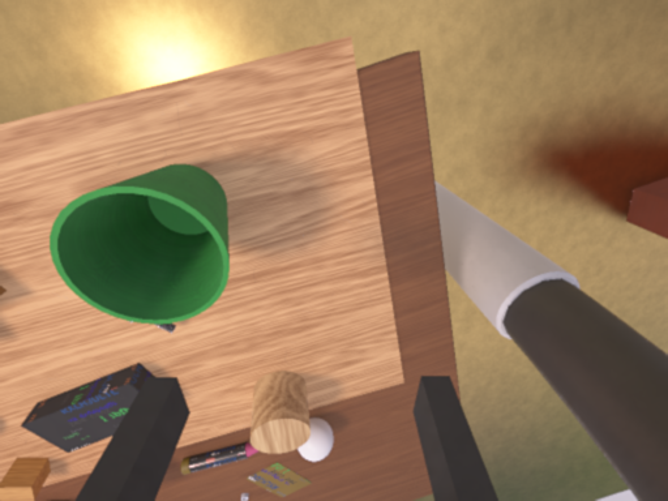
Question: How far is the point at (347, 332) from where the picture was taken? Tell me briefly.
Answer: It's about 314 millimeters away.

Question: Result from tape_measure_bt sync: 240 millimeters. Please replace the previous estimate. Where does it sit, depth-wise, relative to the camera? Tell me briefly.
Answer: 240 millimeters from the camera.

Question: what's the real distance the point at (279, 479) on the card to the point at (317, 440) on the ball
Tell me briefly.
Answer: I get 120 millimeters.

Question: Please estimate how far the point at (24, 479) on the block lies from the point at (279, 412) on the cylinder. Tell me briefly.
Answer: 213 millimeters

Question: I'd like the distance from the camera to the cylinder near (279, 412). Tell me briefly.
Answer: It's 219 millimeters away.

